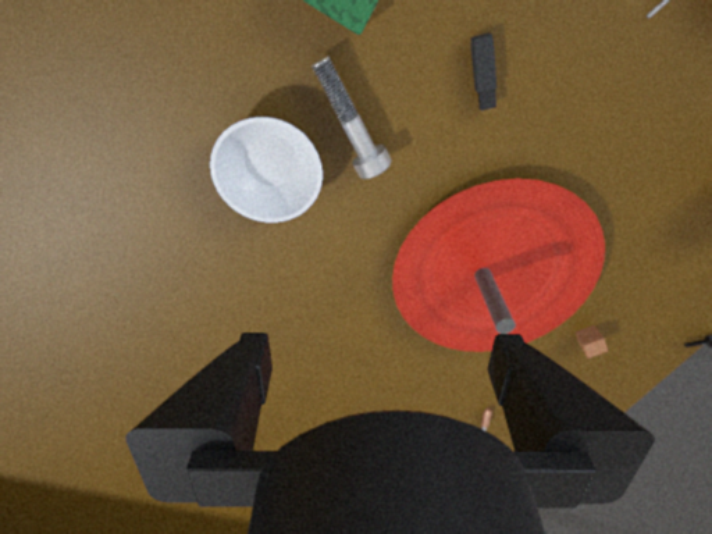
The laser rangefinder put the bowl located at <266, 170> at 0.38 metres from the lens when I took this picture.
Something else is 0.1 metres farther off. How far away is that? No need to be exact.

0.48 metres

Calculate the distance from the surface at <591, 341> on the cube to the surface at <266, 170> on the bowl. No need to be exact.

0.38 metres

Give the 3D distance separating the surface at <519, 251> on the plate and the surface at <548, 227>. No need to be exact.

0.03 metres

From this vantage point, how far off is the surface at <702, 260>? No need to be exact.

0.45 metres

